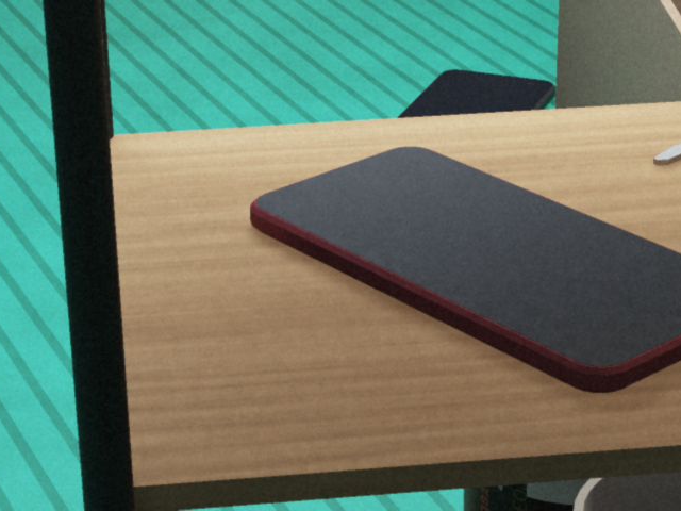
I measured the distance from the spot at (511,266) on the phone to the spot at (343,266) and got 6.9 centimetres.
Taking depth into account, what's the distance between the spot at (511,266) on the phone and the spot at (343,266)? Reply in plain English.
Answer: Taking depth into account, the spot at (511,266) on the phone and the spot at (343,266) are 6.9 centimetres apart.
